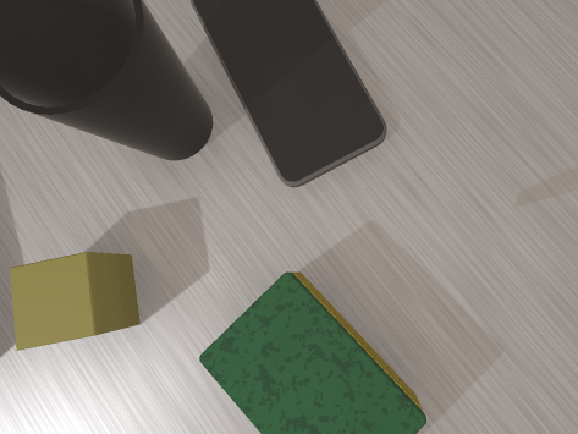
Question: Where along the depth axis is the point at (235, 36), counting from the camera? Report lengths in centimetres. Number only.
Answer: 25.8

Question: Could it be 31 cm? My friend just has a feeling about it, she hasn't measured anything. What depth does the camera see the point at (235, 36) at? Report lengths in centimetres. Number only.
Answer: 25.8

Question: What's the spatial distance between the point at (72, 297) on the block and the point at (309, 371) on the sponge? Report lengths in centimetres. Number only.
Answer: 12.5

